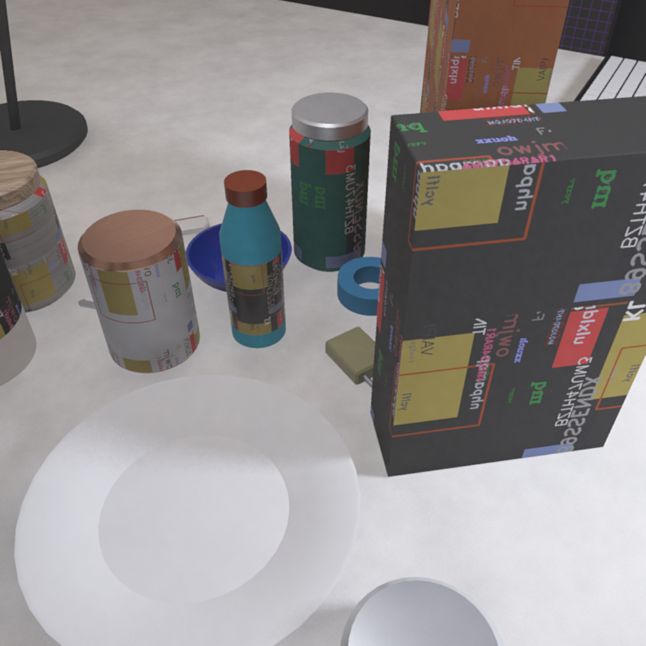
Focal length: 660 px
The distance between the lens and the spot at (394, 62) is 0.994 m.
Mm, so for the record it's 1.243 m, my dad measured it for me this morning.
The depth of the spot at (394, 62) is 1.243 m.
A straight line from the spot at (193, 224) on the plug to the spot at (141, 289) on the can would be 0.266 m long.
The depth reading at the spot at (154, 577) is 0.497 m.
